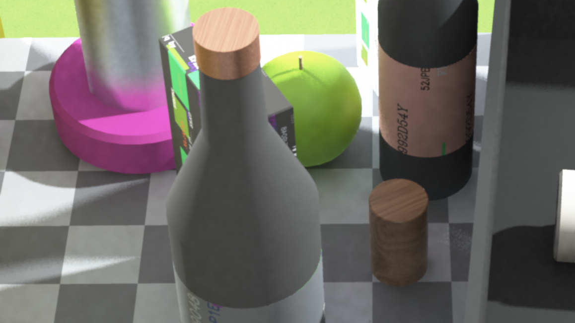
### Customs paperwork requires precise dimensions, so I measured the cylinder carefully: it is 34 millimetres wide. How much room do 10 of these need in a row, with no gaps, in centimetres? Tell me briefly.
That would be 34 centimeters.

